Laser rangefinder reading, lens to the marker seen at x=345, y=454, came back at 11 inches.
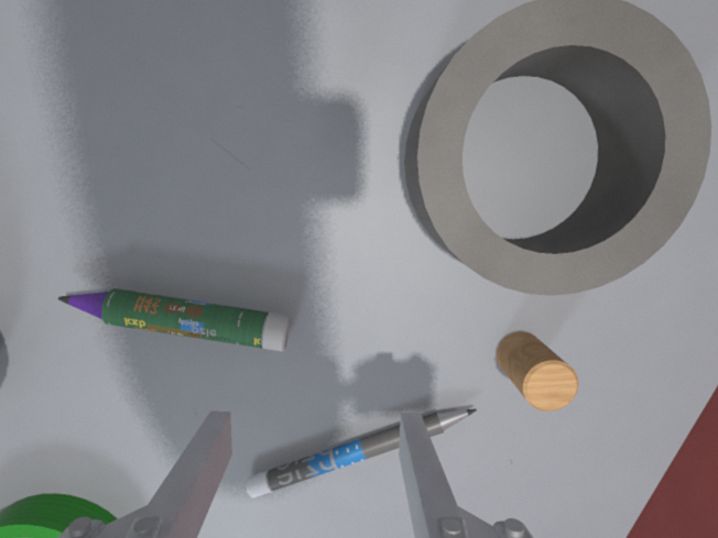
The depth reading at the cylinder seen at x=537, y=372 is 9.1 inches.
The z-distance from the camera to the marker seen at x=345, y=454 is 11 inches.
